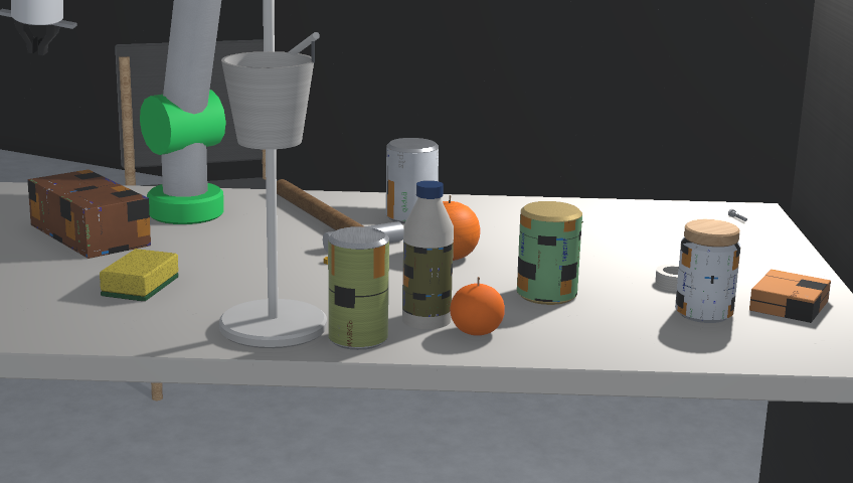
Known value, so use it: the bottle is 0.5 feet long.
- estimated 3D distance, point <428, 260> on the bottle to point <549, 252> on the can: 0.5 feet
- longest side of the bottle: 0.5 feet
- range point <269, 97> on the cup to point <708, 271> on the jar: 1.7 feet
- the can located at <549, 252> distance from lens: 4.5 feet
